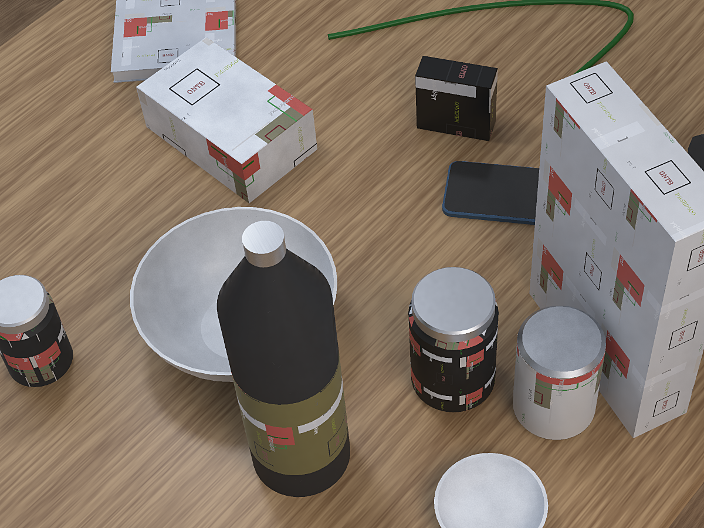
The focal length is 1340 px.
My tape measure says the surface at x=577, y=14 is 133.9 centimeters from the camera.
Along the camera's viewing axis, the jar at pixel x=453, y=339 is 98.7 centimeters out.
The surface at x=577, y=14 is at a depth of 133.9 centimeters.
